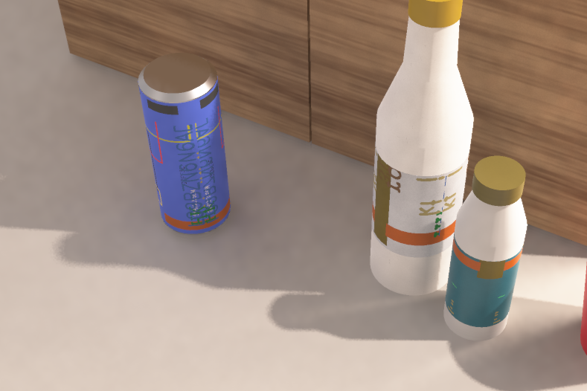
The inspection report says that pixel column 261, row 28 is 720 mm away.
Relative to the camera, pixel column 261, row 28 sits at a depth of 720 mm.
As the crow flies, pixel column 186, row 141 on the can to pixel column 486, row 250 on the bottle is 209 mm.
